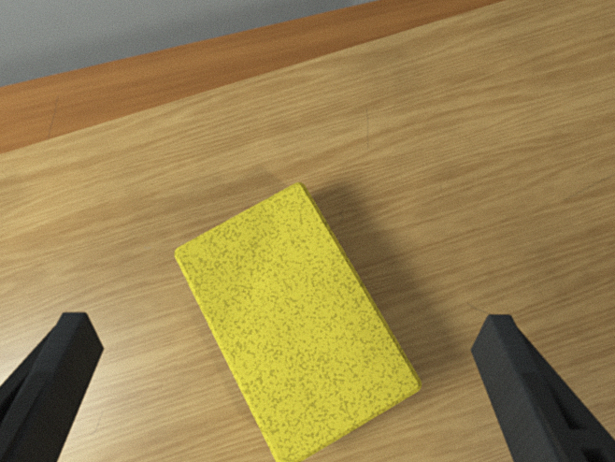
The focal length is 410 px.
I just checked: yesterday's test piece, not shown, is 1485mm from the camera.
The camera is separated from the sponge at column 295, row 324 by 181mm.
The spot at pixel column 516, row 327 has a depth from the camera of 95mm.
